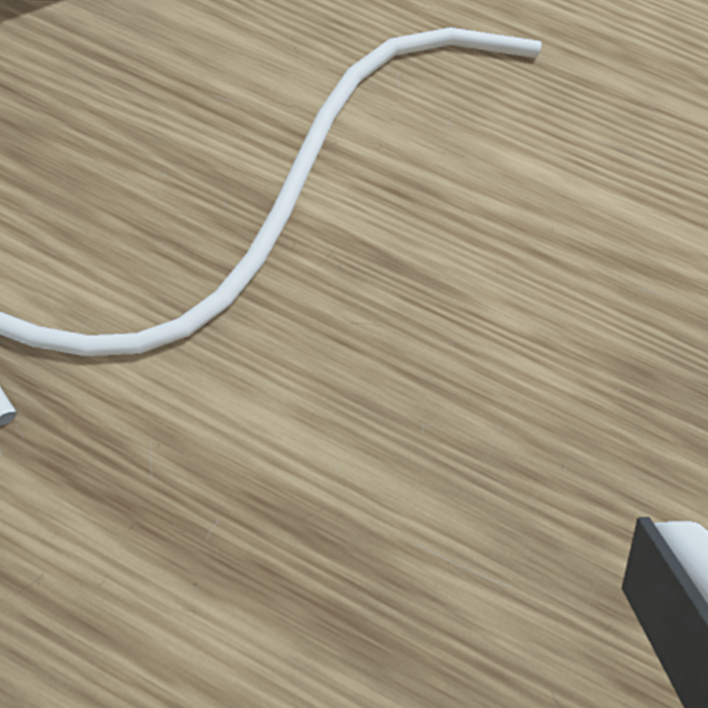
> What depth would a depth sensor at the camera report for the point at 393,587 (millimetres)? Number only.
152
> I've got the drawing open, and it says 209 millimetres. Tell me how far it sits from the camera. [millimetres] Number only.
209
